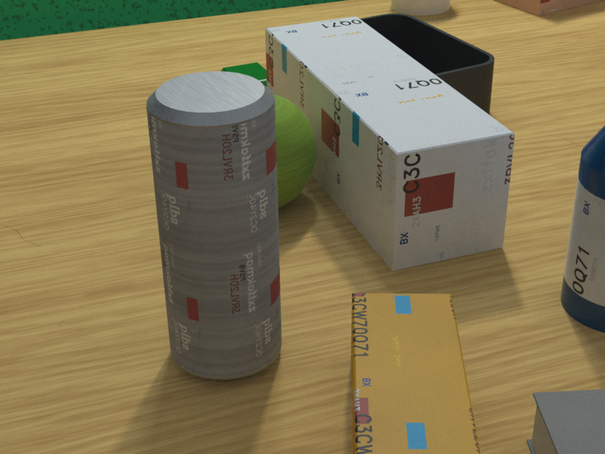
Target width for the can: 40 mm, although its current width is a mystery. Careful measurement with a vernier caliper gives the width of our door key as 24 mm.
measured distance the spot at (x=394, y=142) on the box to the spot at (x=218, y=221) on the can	137 mm
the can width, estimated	51 mm
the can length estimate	139 mm
